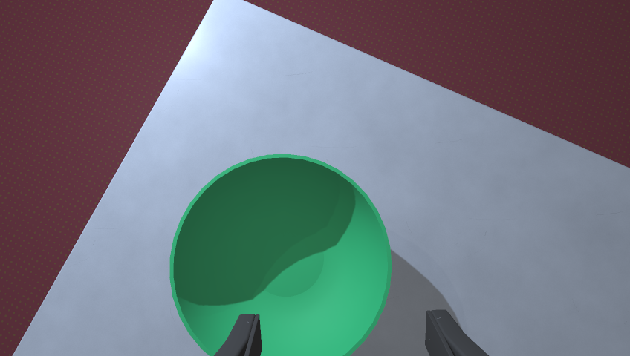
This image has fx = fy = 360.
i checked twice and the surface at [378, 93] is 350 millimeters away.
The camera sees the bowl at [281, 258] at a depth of 322 millimeters.
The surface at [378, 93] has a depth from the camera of 350 millimeters.
